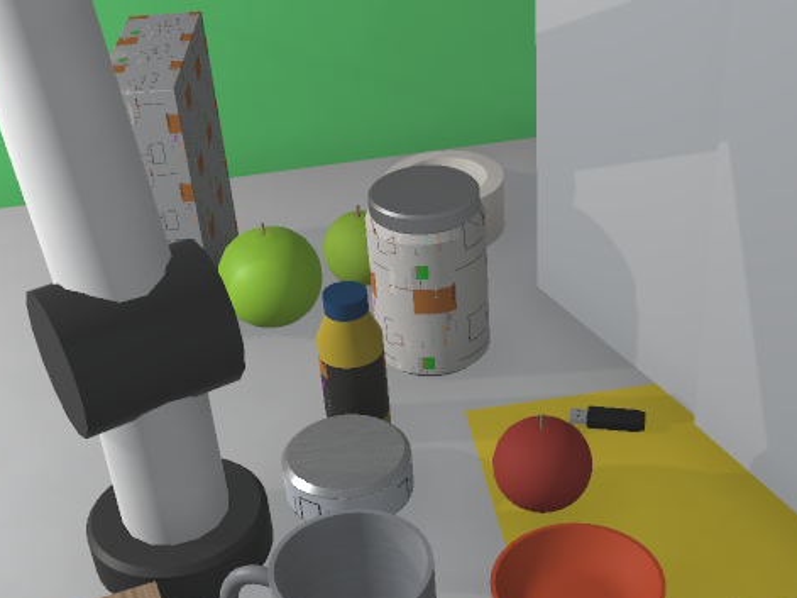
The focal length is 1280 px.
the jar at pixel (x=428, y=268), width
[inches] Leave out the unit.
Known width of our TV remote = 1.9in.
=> 3.2
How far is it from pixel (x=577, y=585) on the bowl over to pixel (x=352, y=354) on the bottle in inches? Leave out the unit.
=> 8.4
